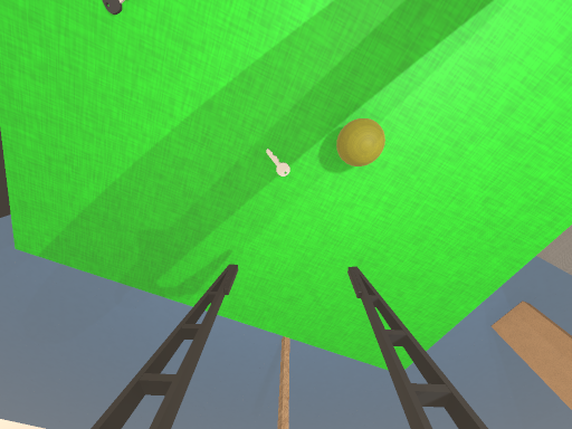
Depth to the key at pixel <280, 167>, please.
The camera is 0.325 metres from the key at pixel <280, 167>.
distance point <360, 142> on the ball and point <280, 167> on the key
My estimate is 0.122 metres.
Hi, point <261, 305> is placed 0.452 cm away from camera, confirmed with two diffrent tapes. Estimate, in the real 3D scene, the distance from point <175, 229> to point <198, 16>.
About 0.312 metres, straight-line.
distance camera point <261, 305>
That 0.452 cm doesn't fit this picture. I'd estimate 0.452 metres.
